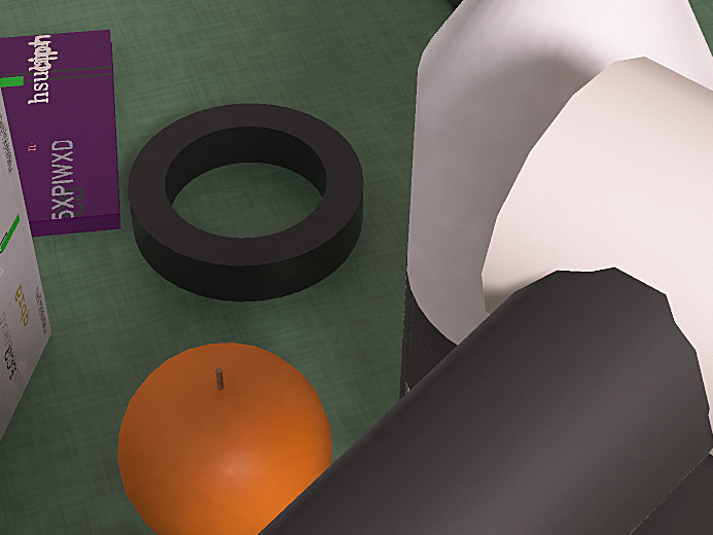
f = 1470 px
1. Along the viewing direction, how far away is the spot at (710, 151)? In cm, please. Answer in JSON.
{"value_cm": 29.3}
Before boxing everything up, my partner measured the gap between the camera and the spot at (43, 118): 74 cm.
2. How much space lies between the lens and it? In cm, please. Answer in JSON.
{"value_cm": 74}
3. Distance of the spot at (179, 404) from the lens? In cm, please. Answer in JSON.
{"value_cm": 53.8}
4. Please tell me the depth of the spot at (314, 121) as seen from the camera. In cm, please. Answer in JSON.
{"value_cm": 71.9}
